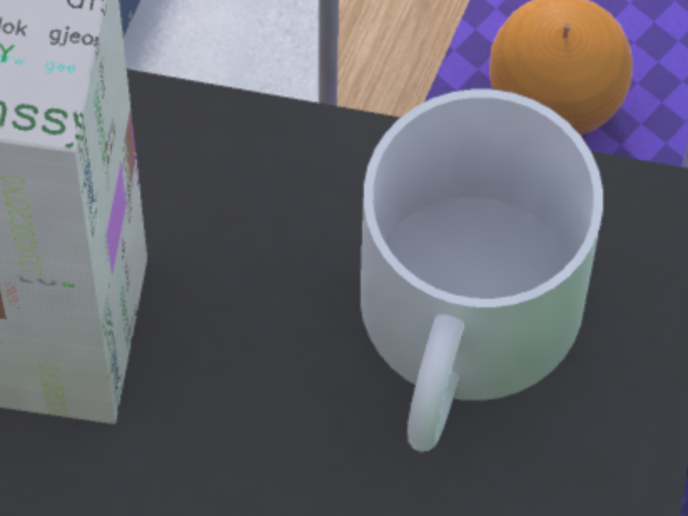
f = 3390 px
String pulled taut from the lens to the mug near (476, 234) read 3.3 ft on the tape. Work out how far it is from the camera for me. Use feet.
3.3
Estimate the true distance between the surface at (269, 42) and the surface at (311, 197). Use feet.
1
